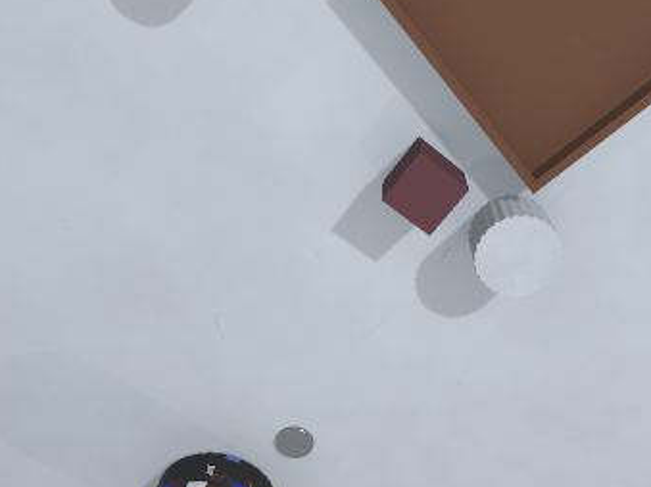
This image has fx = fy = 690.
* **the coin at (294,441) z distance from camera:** 37 cm
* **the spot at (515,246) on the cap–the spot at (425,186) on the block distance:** 4.7 cm
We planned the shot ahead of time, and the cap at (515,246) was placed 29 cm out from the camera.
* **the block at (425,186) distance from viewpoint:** 28.6 cm
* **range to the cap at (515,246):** 29 cm
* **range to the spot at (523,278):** 29.5 cm
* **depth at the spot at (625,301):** 32.4 cm
